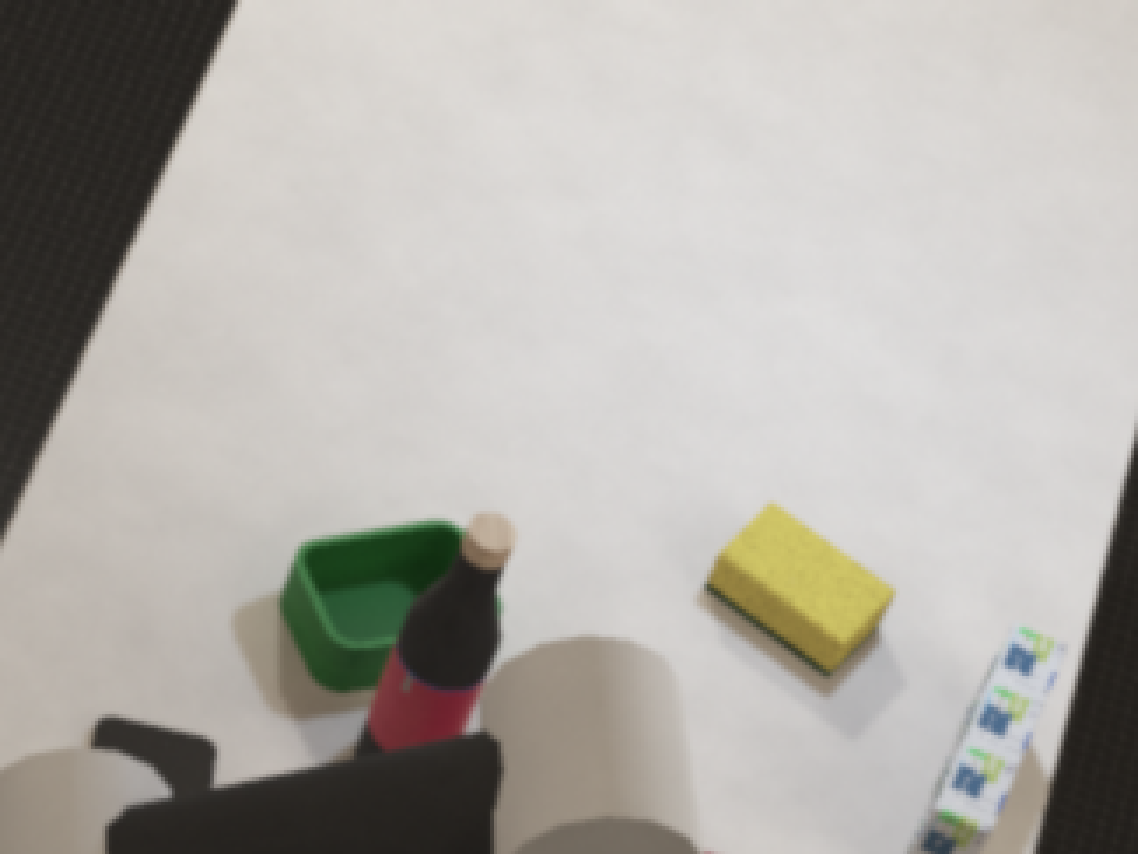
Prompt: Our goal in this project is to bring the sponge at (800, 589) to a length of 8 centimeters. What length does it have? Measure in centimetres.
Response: 11

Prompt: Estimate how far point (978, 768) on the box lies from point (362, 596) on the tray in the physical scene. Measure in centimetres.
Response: 41

